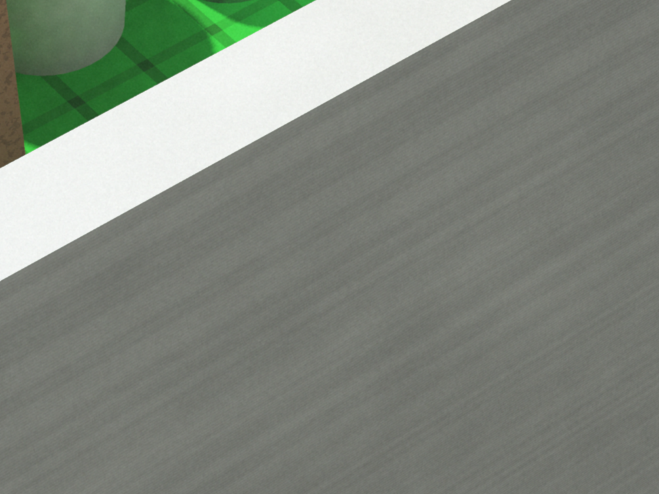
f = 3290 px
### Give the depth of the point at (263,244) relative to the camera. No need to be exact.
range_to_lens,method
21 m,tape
That 21 m doesn't fit this picture. I'd estimate 21 inches.

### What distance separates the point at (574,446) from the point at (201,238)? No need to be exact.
Approx. 5 inches

